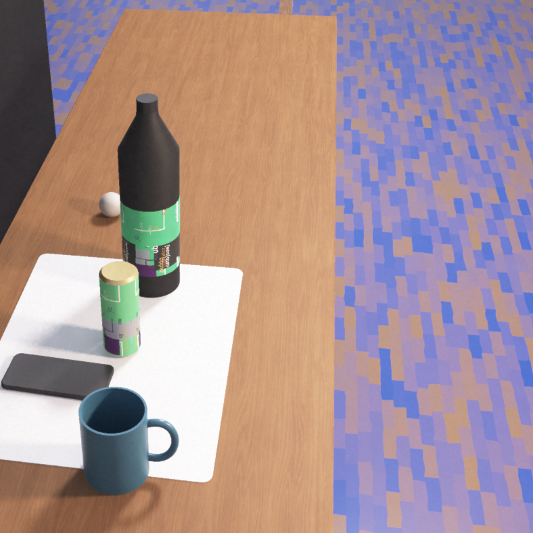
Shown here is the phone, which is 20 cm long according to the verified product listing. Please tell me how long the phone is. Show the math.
True size = 20.0 cm (from the question)
Answer: 20.0 cm
